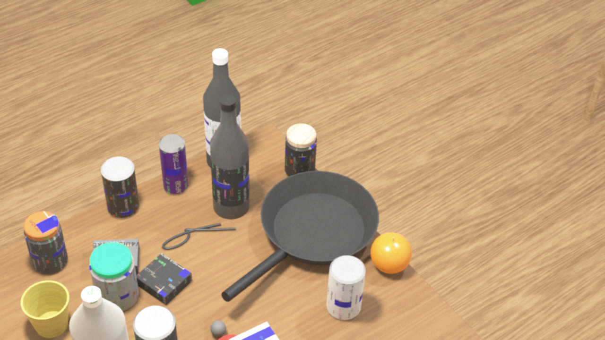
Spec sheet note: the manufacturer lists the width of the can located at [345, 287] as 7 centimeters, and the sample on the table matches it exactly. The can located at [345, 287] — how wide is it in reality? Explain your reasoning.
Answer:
Actual span = 7.0 cm, as given
No estimate is needed, so the answer is 7.0 cm.
